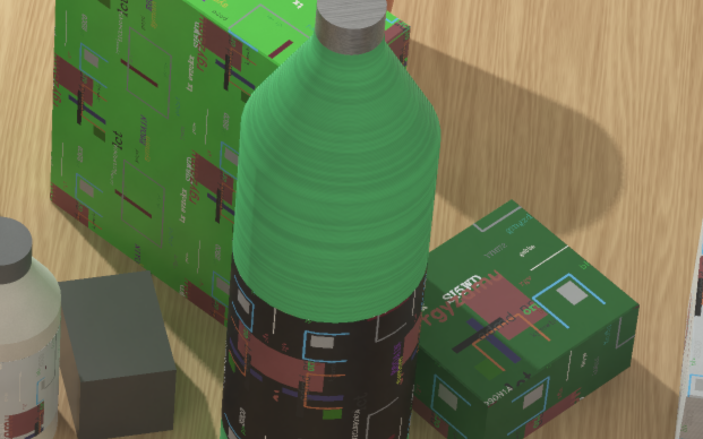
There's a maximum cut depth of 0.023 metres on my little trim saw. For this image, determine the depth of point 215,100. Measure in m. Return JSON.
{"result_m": 2.39}
